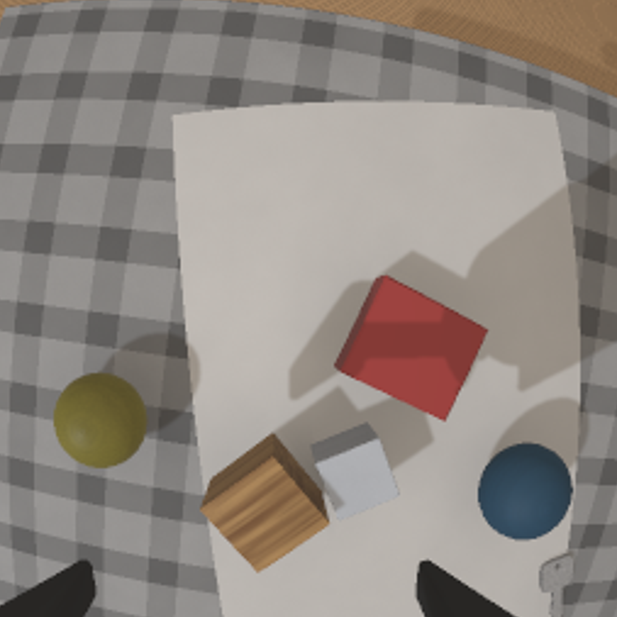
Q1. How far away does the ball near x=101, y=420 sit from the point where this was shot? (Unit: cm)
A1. 18

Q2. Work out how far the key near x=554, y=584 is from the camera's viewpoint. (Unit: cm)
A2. 23.4

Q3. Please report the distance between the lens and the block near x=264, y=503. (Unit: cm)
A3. 18.7

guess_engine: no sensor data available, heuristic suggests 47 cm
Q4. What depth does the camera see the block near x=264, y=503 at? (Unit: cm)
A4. 18.7

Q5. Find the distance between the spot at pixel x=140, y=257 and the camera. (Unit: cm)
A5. 22.1

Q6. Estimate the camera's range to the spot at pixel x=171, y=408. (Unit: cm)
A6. 22.2

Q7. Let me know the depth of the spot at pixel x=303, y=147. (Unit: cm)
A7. 22.6

